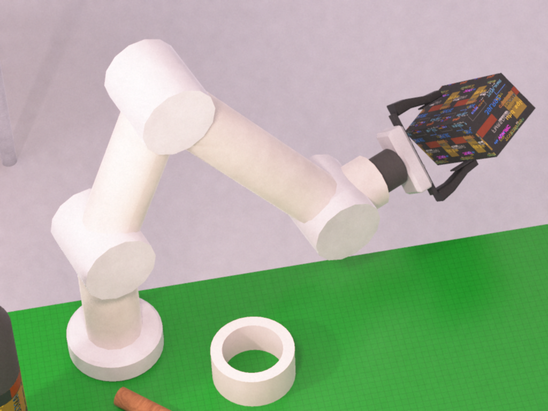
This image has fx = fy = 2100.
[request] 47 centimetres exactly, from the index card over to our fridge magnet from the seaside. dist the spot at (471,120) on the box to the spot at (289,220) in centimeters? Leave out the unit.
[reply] 103
